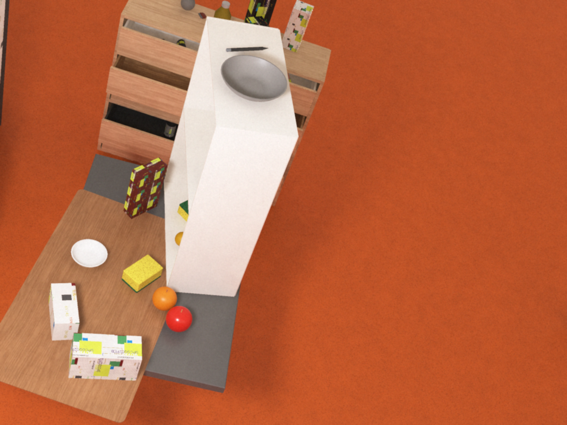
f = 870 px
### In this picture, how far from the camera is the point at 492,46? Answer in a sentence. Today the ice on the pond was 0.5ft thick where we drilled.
The camera is separated from the point at 492,46 by 17.5ft.

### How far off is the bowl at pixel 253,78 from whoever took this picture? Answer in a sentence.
The bowl at pixel 253,78 is at a depth of 6.9ft.

